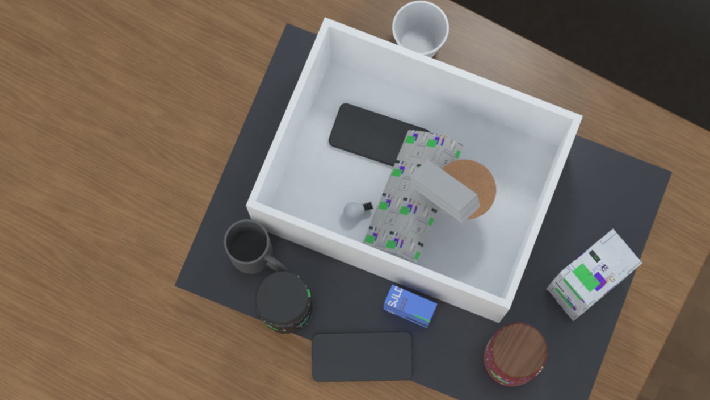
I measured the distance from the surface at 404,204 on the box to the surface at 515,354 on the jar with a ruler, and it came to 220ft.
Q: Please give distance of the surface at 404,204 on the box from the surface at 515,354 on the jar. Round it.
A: About 1ft, going by the photo. Is 220ft a typo?
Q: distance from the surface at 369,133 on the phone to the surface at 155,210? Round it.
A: 1ft
